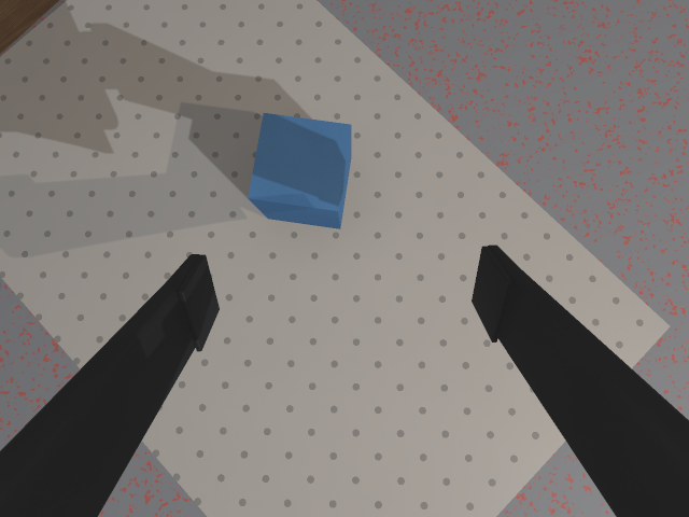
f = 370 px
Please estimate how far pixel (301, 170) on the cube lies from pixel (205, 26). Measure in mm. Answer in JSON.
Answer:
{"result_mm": 144}
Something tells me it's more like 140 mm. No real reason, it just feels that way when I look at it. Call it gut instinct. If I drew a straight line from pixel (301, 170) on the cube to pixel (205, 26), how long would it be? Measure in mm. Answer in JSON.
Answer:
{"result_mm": 144}
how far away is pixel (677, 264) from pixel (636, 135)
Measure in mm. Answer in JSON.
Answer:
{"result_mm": 83}
